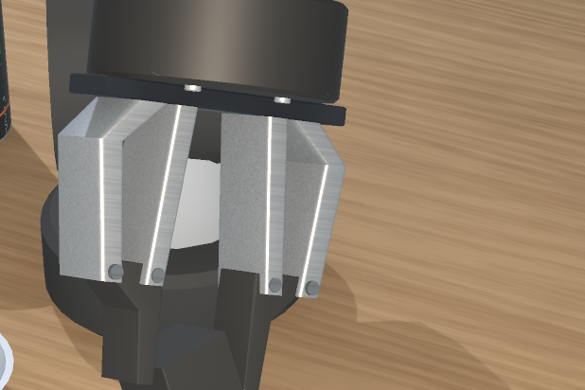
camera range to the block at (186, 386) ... 85.9 centimetres
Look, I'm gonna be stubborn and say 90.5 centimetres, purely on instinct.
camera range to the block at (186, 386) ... 85.9 centimetres
